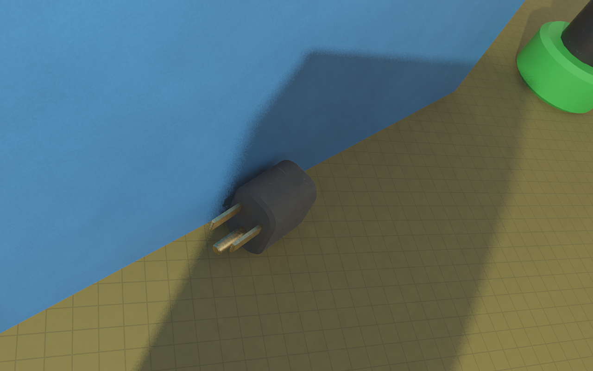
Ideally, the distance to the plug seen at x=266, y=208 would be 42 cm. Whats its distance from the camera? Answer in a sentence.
The distance from the camera to the plug seen at x=266, y=208 is 21.7 cm.
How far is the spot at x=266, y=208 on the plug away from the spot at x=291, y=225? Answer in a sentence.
Between the spot at x=266, y=208 on the plug and the spot at x=291, y=225, the distance is 2.7 cm.
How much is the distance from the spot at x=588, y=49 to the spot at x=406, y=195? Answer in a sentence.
From the spot at x=588, y=49 to the spot at x=406, y=195 it is 19.1 cm.
